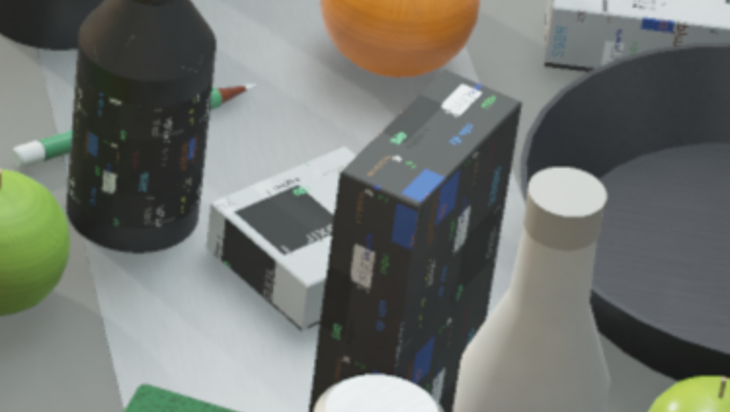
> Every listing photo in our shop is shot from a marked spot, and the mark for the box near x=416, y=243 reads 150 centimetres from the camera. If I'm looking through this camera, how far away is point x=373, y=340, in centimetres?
153
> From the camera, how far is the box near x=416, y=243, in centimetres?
150
